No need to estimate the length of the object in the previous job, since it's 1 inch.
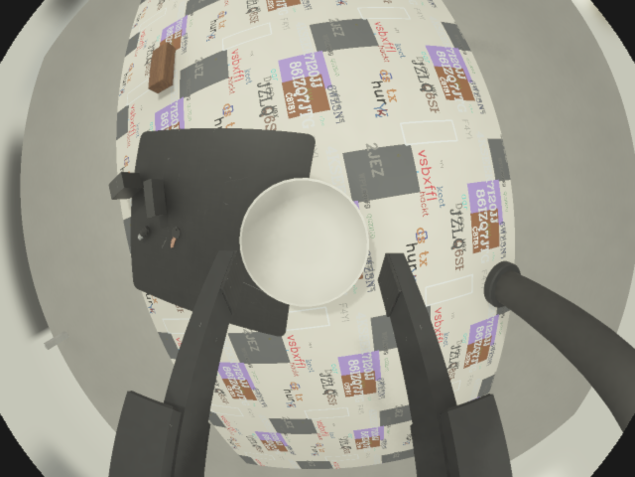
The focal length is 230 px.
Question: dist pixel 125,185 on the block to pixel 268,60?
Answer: 14 inches

